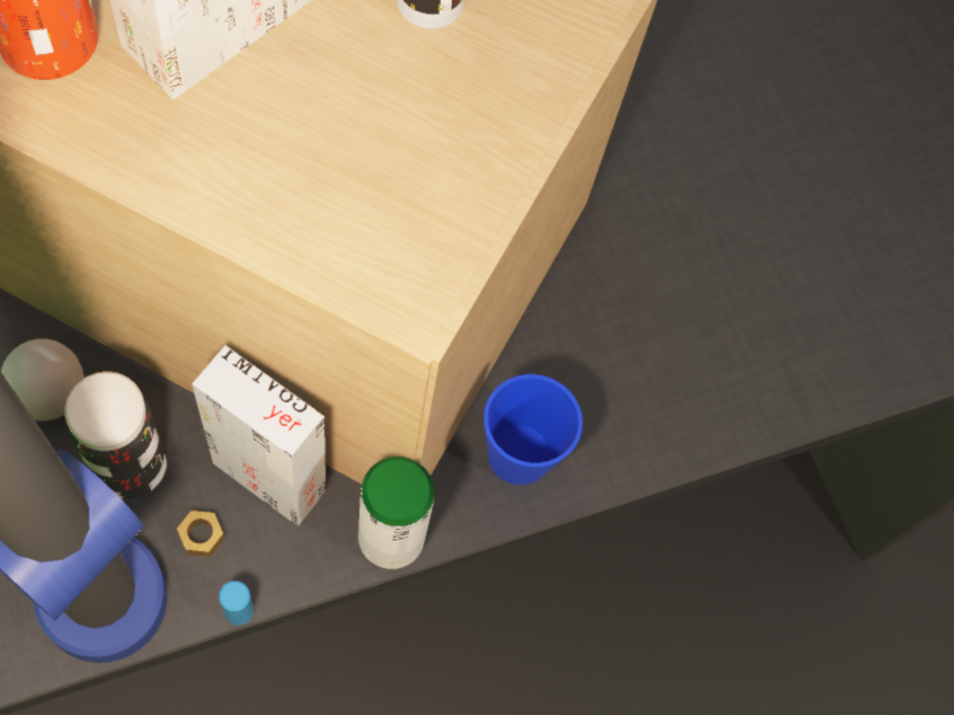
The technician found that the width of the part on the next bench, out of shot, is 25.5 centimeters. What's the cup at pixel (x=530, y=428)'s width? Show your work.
Distance ≈ 108.9 cm
Endpoints: (490, 463), (565, 388)
Size in pixels = √((565 − 490)² + (463 − 388)²) = 106 px
Focal length ≈ 1390 px
Physical size = distance × size in pixels / focal length = 108.9 × 106 / 1390 = 8.3 cm
